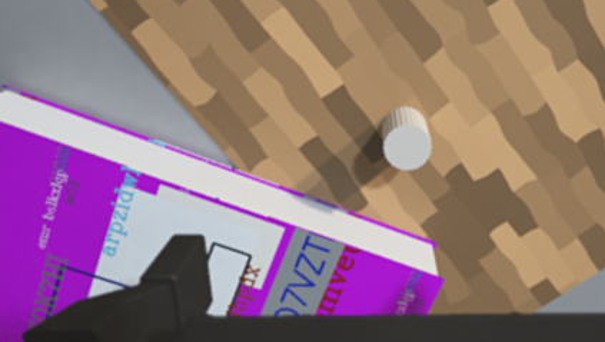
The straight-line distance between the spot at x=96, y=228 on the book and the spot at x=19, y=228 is 27 millimetres.
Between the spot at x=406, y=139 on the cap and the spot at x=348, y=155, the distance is 37 millimetres.
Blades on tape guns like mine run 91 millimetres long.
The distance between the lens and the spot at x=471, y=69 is 254 millimetres.
